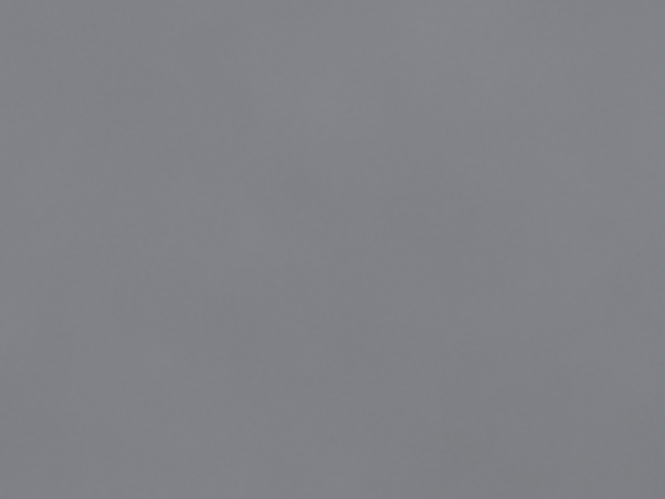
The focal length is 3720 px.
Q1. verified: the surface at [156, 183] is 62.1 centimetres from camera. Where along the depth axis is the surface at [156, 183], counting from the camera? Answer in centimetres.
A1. 62.1 centimetres

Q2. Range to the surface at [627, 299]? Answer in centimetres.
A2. ~61.9 centimetres

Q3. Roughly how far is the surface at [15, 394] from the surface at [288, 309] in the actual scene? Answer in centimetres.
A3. ~5.1 centimetres

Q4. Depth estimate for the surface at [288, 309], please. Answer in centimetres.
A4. ~62.7 centimetres

